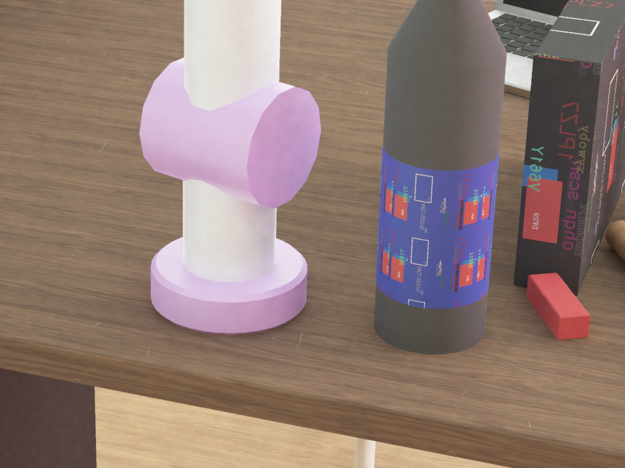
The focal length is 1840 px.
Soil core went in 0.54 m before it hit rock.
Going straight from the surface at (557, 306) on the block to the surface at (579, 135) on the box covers 0.14 m.
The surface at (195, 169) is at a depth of 1.4 m.
